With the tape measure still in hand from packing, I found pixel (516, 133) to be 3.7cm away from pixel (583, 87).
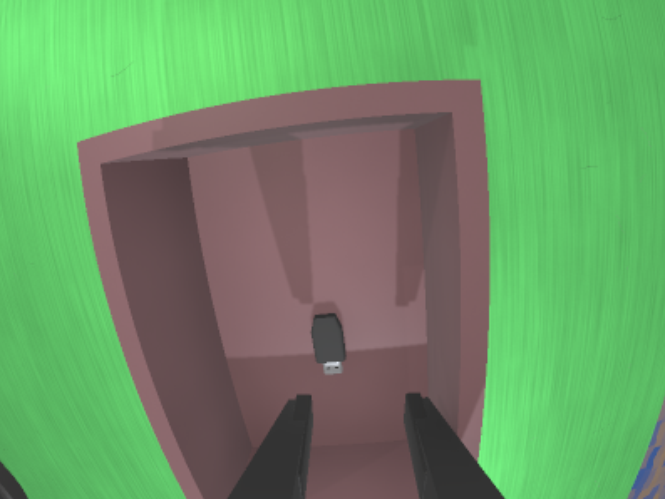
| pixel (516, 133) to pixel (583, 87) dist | 3.7cm. |
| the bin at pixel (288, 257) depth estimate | 14cm. |
